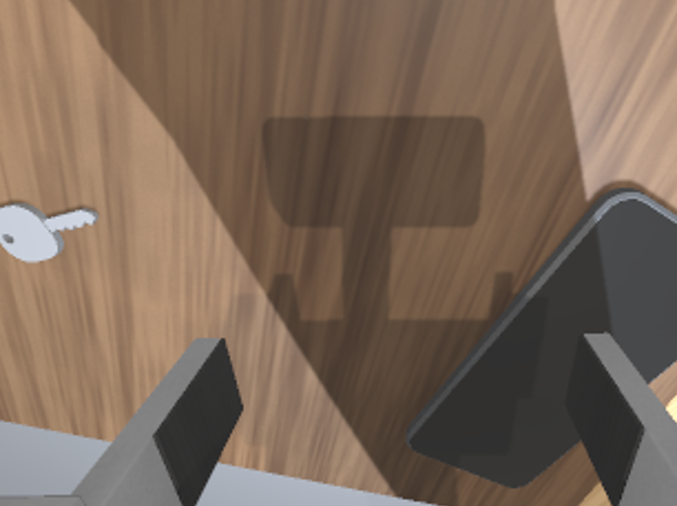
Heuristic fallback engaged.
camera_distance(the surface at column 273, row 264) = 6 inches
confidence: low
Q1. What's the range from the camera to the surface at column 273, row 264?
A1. 6.9 inches.

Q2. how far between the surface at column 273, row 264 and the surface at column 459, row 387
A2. 3.8 inches.

